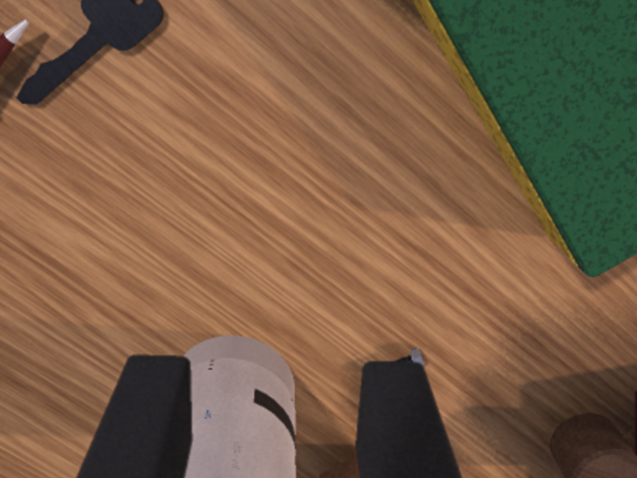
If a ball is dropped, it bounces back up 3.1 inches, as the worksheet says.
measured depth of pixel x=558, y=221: 7.2 inches
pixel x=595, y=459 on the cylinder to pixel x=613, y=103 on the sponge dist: 4.9 inches
